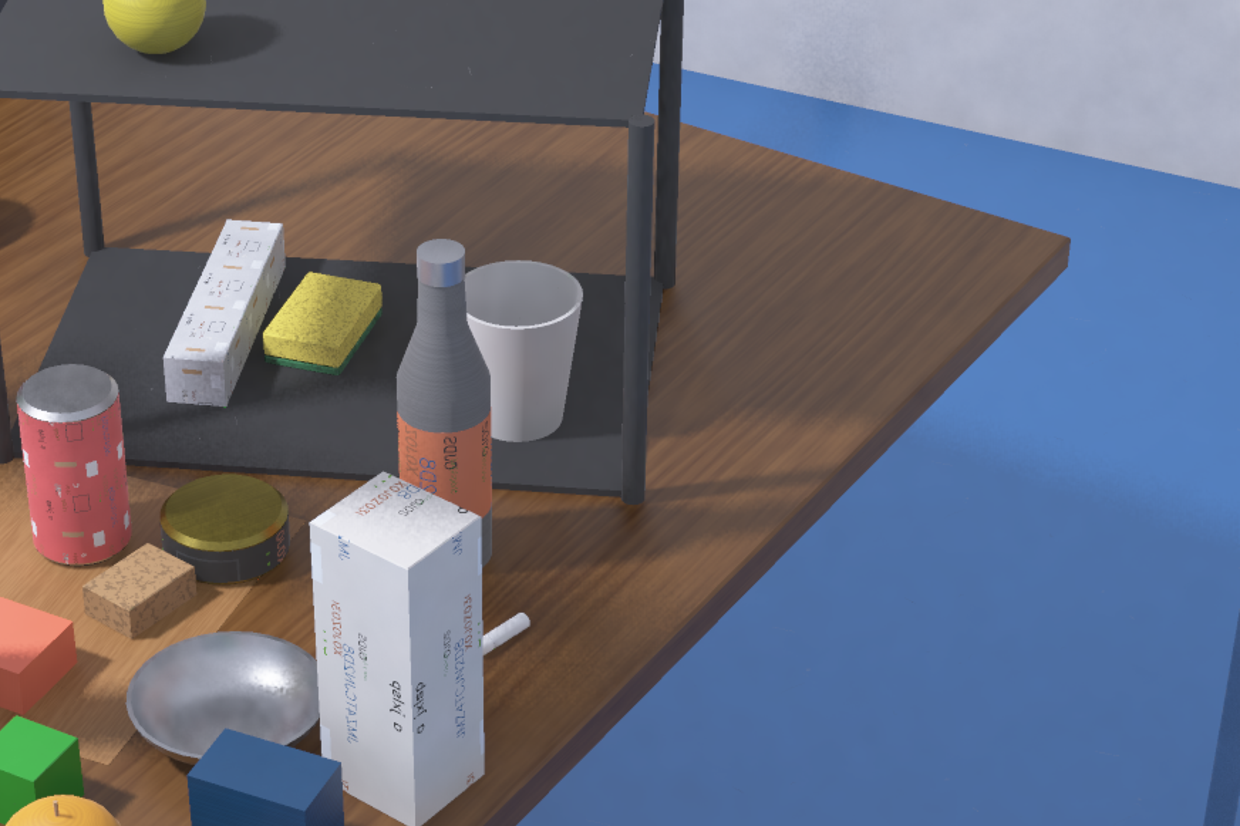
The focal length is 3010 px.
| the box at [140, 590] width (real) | 0.05 meters |
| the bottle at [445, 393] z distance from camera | 1.89 meters |
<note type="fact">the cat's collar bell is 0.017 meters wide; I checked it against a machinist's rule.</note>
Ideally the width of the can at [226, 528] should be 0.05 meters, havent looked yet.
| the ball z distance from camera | 1.93 meters |
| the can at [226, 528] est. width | 0.08 meters |
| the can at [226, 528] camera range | 1.97 meters |
